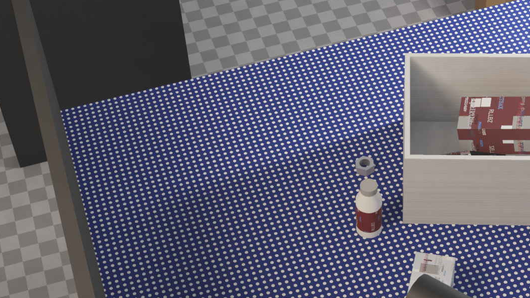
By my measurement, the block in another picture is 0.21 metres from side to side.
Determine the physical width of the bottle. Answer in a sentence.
Width-wise, the bottle comes in at 0.04 metres.
